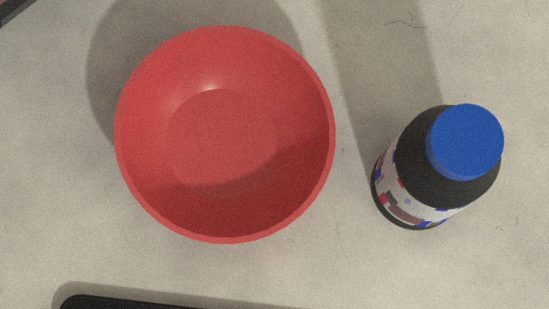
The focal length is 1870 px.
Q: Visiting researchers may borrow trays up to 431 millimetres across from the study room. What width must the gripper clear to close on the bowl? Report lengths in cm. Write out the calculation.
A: Depth ≈ 85.4 cm
Endpoints: (113, 134), (335, 134)
Span in the image = 335 − 113 = 222 px
Physical span = depth × span in the image / focal length = 85.4 × 222 / 1870 = 10.1 cm
